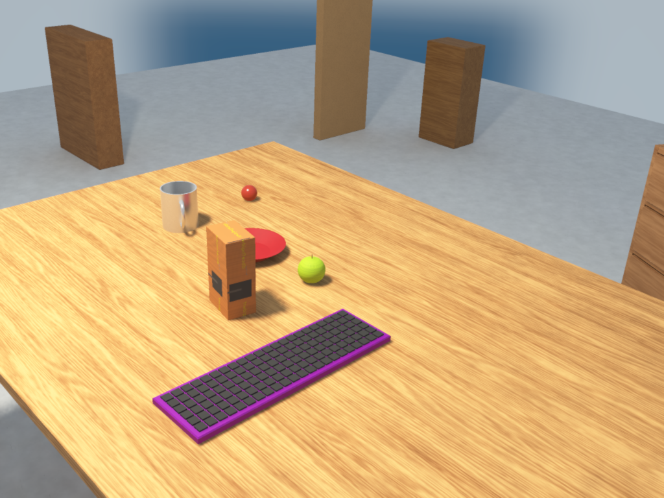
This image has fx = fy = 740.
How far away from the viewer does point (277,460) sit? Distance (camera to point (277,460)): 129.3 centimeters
129.3 centimeters.
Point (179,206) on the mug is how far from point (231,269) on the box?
48.7 centimeters
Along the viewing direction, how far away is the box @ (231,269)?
It's 163.4 centimeters away.
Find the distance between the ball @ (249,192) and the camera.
It's 227 centimeters away.
